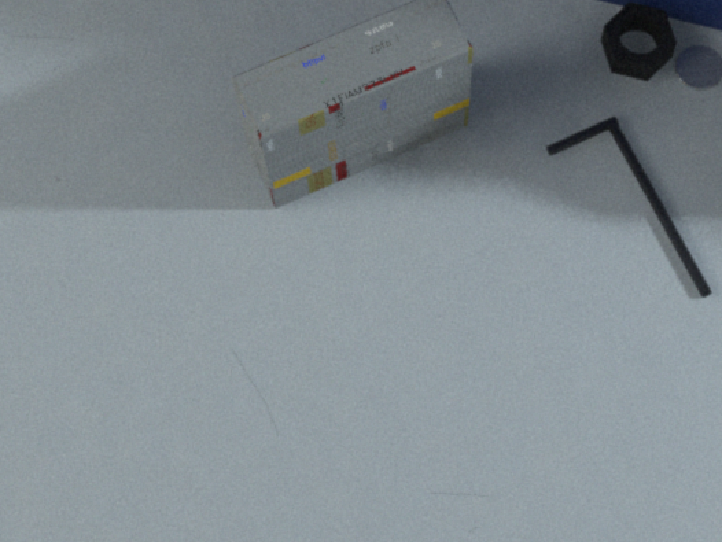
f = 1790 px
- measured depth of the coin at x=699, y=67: 28 inches
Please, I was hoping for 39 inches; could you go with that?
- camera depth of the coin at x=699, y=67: 28 inches
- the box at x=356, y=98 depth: 25 inches
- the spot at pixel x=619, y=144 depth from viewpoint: 28 inches
